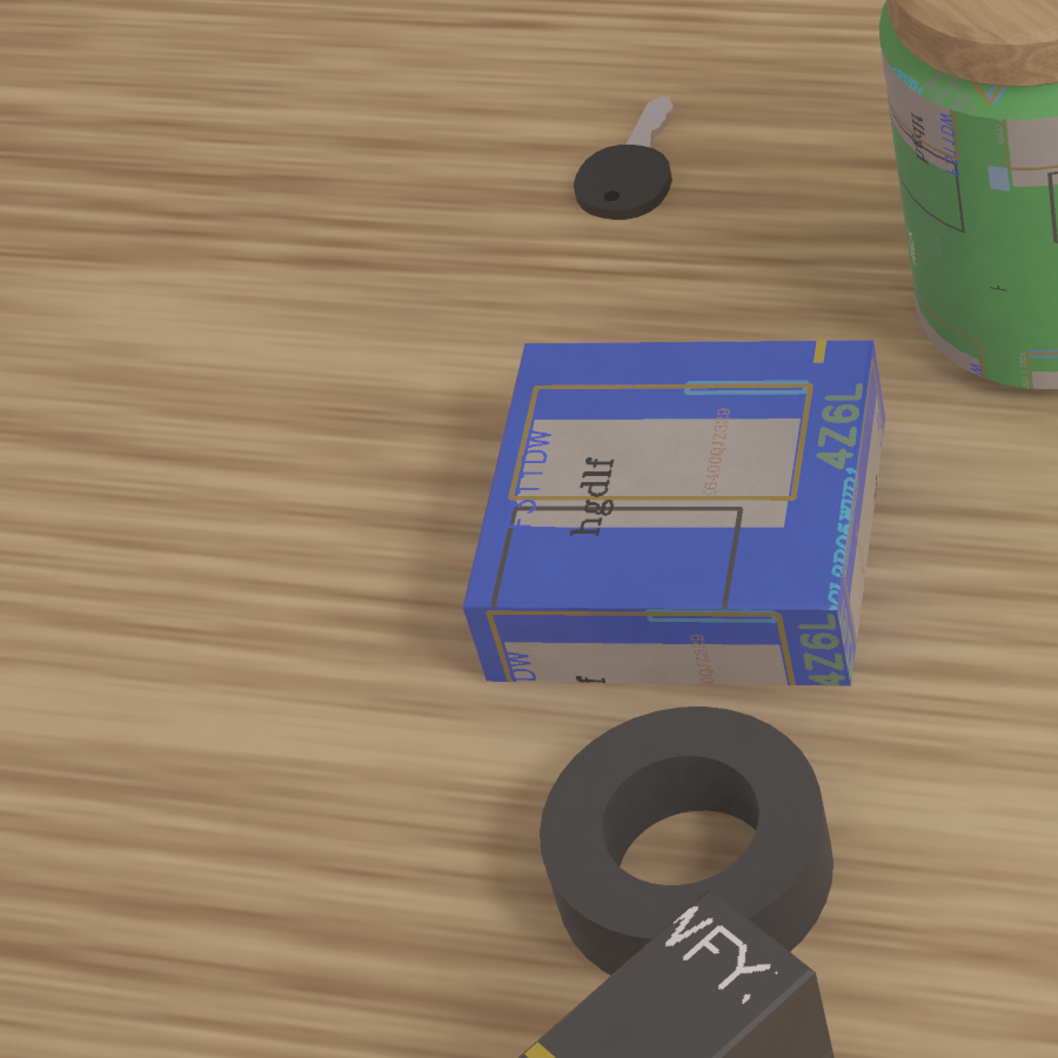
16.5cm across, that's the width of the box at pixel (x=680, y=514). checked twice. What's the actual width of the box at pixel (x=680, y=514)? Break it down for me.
Actual size = 16.5 cm, as given
No estimate is needed, so the answer is 16.5 cm.
